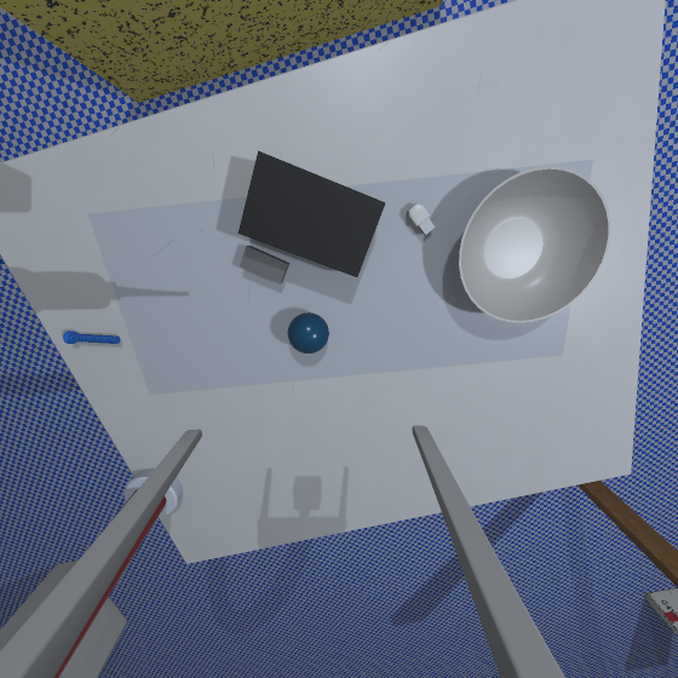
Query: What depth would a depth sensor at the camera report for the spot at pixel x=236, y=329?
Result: 43.7 cm.
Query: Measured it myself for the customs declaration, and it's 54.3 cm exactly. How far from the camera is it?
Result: 54.3 cm.
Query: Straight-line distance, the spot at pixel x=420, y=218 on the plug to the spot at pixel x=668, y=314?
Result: 162.4 cm.
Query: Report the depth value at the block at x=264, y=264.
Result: 48.2 cm.
